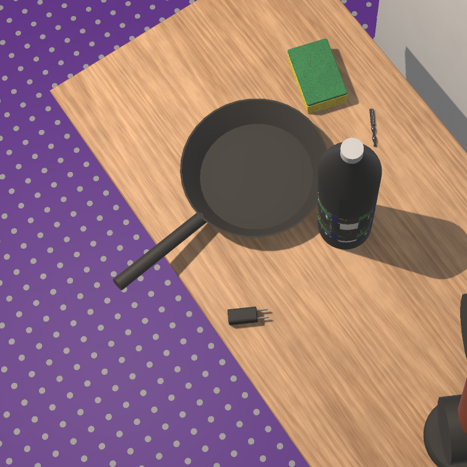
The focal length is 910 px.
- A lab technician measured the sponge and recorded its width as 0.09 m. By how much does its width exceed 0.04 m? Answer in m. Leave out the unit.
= 0.05
